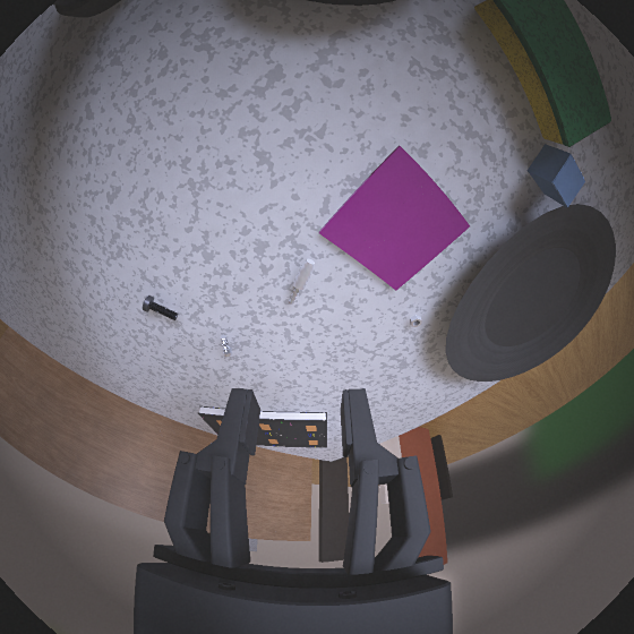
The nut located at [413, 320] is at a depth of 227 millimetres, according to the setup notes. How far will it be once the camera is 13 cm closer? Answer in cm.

9.7 cm

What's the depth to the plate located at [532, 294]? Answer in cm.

Approximately 20.1 cm

